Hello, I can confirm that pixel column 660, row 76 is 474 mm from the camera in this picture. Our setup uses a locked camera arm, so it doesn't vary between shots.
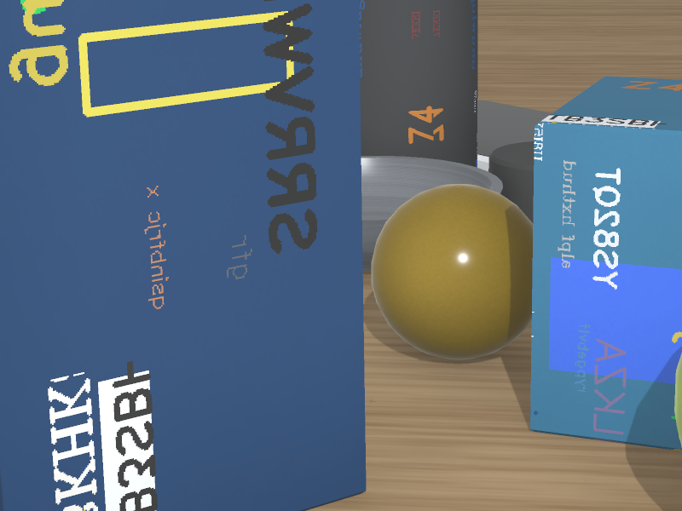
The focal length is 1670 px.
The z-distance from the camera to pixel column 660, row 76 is 474 mm.
